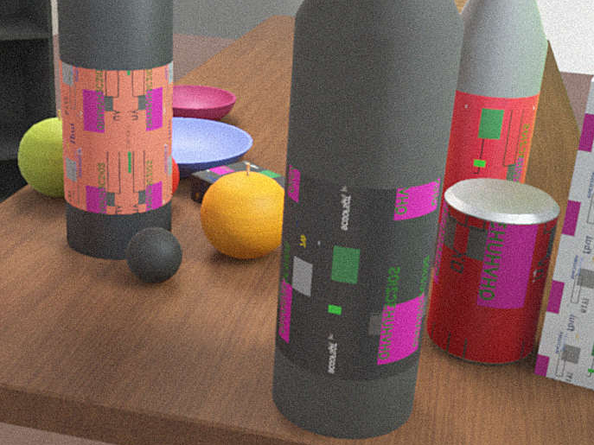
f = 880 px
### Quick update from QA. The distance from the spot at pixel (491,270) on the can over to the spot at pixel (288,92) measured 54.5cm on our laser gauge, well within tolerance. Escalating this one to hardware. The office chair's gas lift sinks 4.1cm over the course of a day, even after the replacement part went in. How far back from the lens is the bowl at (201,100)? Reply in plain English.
The bowl at (201,100) has a depth from the camera of 84.9cm.

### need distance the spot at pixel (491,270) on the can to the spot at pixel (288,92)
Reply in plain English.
In the real scene, the spot at pixel (491,270) on the can and the spot at pixel (288,92) are separated by 54.5cm, point to point.

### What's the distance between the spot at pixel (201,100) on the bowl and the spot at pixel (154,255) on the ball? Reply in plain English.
A straight line from the spot at pixel (201,100) on the bowl to the spot at pixel (154,255) on the ball would be 38cm long.

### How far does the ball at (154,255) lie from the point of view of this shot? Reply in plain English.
Relative to the camera, the ball at (154,255) sits at a depth of 49.4cm.

